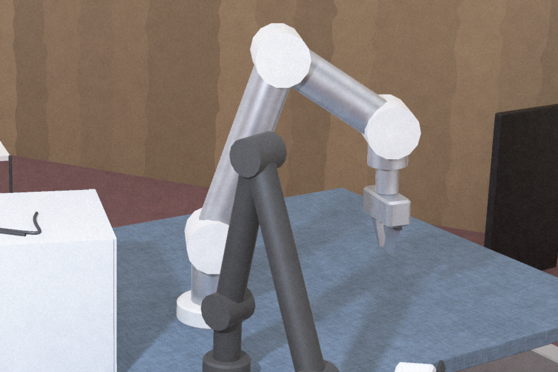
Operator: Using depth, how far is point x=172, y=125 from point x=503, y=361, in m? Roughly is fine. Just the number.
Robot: 2.6
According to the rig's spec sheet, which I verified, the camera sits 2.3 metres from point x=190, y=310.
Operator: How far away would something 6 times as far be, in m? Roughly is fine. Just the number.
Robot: 13.8
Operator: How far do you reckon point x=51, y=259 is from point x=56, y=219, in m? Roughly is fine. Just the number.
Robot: 0.1
